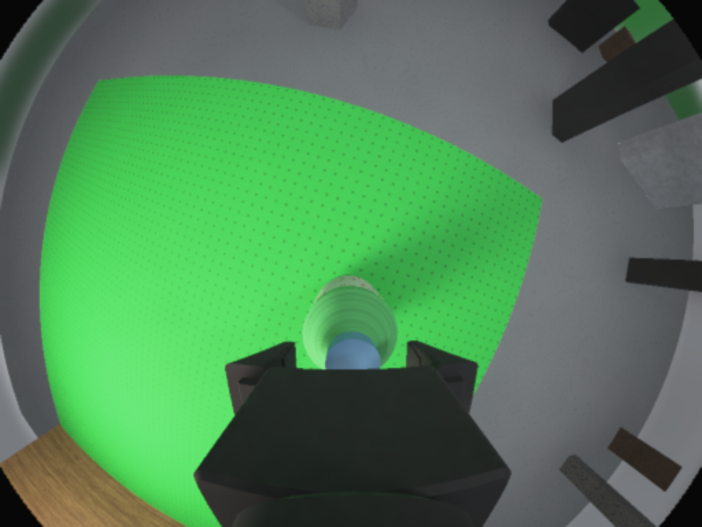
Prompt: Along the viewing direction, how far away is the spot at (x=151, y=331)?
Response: 28 centimeters

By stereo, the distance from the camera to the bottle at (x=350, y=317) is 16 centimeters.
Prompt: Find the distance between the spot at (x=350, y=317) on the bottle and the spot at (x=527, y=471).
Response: 214 centimeters

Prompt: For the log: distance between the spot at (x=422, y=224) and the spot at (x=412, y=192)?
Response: 4 centimeters

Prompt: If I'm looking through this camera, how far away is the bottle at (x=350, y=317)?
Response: 16 centimeters

